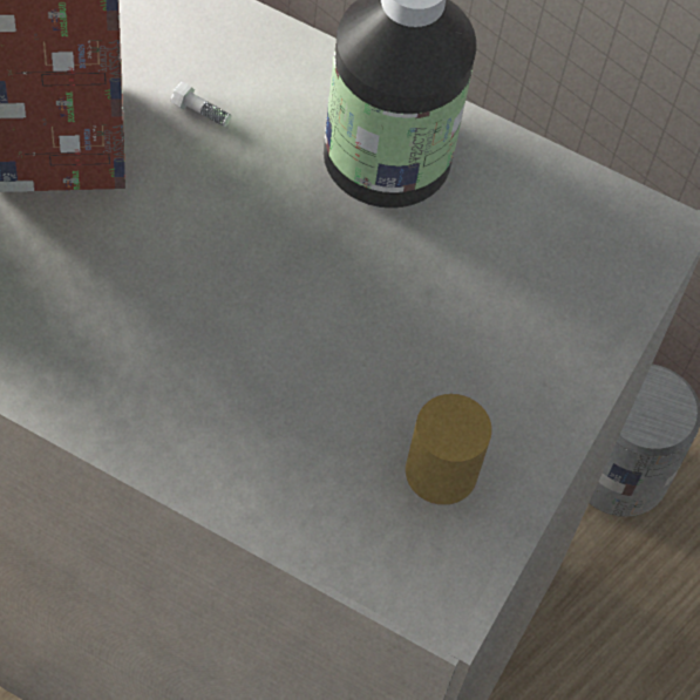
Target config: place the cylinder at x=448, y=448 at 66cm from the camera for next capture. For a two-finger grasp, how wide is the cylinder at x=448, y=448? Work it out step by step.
Distance from the camera ~ 87.9 cm
Endpoints: (412, 440), (483, 458)
Size in pixels = sqrt((483 - 412)**2 + (458 - 440)**2) = 73 px
Focal length ~ 1910 px
Real size = distance from the camera * size in pixels / focal length = 87.9 * 73 / 1910 = 3.4 cm
